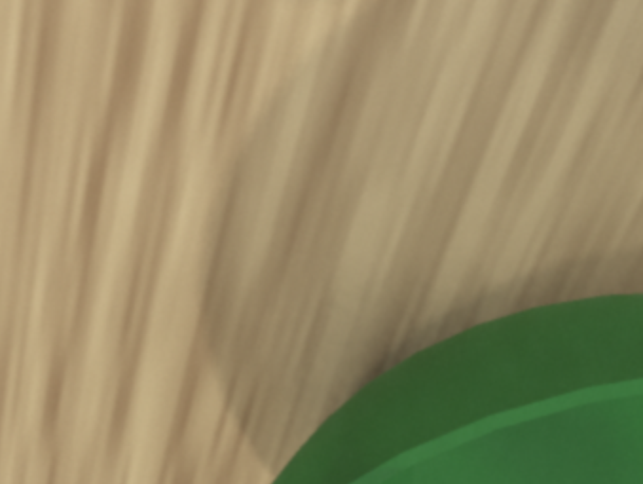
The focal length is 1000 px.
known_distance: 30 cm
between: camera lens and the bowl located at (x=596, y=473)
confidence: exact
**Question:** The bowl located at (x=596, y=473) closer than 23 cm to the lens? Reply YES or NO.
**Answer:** NO

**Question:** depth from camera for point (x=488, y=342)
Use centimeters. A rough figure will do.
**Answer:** 21 cm

